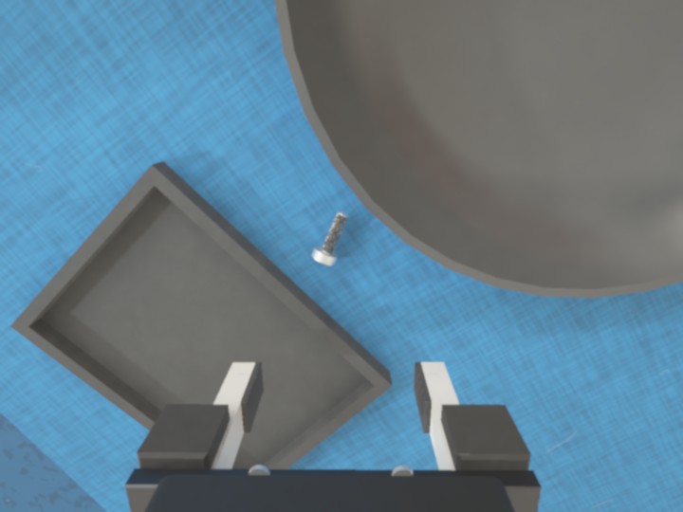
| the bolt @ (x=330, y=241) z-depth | 6.6 inches |
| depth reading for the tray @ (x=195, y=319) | 7.2 inches |
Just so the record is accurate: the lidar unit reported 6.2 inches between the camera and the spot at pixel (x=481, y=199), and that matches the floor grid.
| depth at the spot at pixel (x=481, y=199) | 6.2 inches |
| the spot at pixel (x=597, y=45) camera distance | 6 inches |
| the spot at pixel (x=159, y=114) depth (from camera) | 6.5 inches |
